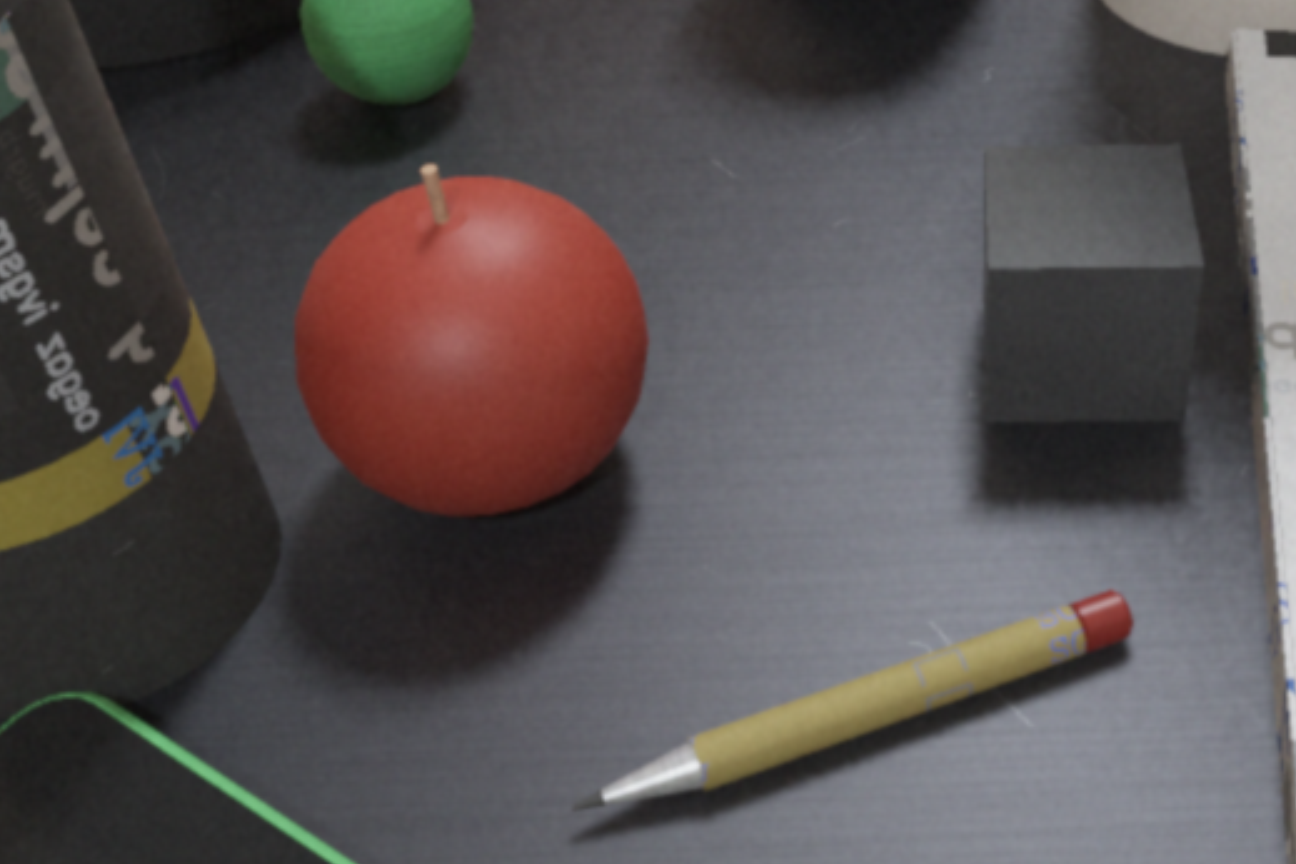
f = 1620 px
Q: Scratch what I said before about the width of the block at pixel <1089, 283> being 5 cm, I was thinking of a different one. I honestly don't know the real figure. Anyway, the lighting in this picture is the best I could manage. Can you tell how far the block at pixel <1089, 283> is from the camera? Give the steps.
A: Physical span ~ 3.8 cm
Edge pixels: (985, 283), (1199, 283)
Span in the image = 1199 - 985 = 214 px
Distance = focal length * physical span / span in the image = 1620 * 3.8 / 214 = 28.8 cm
